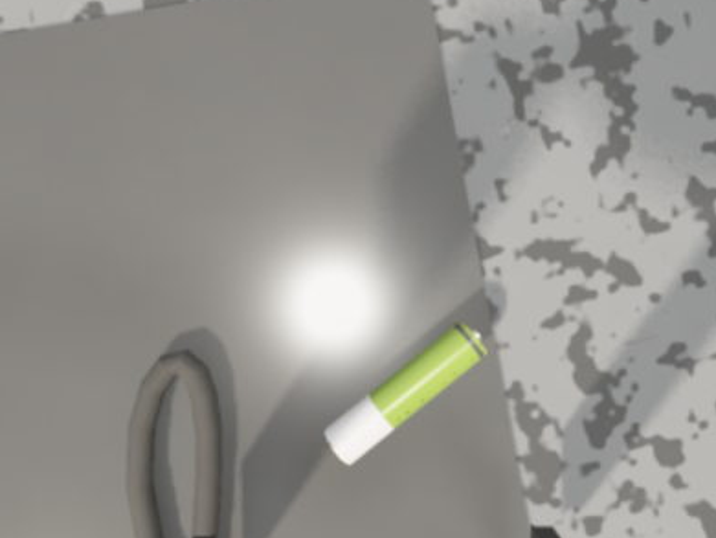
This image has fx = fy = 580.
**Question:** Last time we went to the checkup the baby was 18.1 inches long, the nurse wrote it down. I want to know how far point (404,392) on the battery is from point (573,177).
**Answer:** approx. 2.8 inches

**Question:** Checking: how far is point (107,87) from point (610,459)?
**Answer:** approx. 6.3 inches

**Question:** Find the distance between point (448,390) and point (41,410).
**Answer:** approx. 4.1 inches

